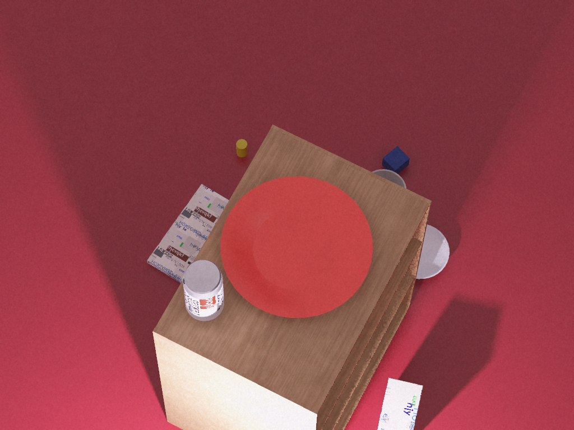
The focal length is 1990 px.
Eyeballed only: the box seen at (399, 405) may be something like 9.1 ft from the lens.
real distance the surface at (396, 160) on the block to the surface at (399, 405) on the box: 1.7 ft
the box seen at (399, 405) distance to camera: 11.6 ft
